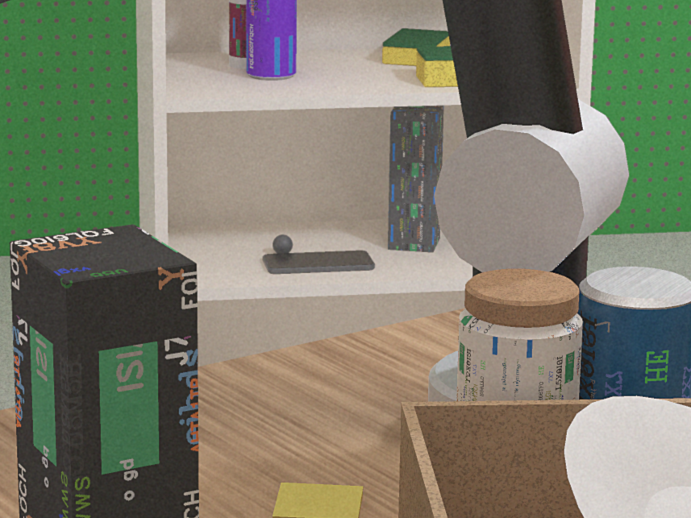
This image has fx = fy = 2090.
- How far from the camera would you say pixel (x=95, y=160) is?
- 3702 mm
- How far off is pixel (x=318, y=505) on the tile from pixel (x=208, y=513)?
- 61 mm
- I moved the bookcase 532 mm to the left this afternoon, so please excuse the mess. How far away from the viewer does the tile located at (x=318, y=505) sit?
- 1161 mm
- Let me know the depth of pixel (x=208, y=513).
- 1160 mm
